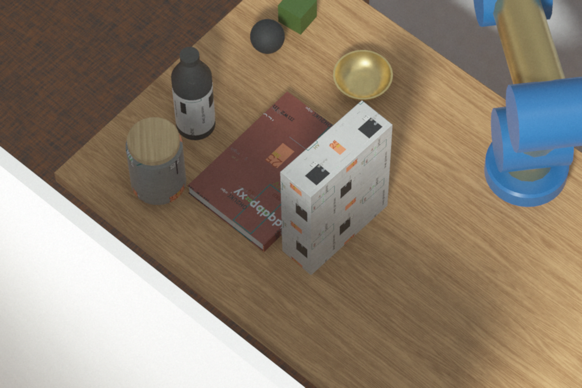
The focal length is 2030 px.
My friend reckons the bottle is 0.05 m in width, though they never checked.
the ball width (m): 0.06
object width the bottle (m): 0.06
